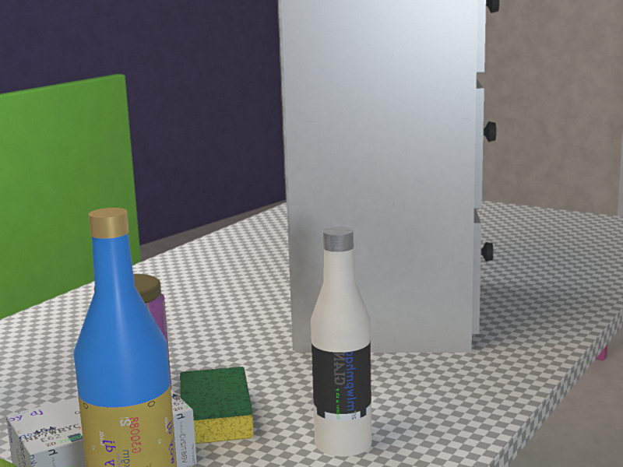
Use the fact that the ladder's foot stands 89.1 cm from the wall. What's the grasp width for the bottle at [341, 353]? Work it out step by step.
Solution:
Distance: about 95.1 cm
Edge pixels: (312, 341), (370, 340)
Size in the image = sqrt((370 - 312)^2 + (341 - 340)^2) = 58 px
Focal length: about 950 px
Real size = distance * size in the image / focal length = 95.1 * 58 / 950 = 5.8 cm
